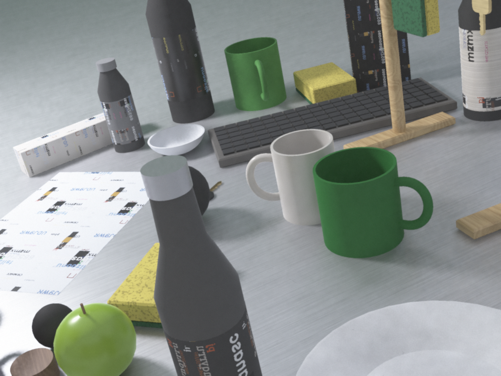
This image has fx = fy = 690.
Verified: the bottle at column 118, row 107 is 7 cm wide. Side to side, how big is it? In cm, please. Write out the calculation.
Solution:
True size: about 7.0 cm, as given
There's nothing to calculate: the width is 7.0 cm.
